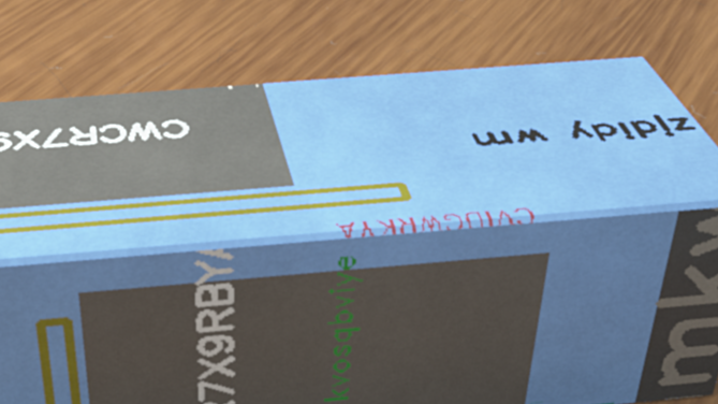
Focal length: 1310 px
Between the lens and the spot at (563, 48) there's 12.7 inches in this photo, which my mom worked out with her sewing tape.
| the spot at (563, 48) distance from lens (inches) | 12.7 |
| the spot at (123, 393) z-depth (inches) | 7.6 |
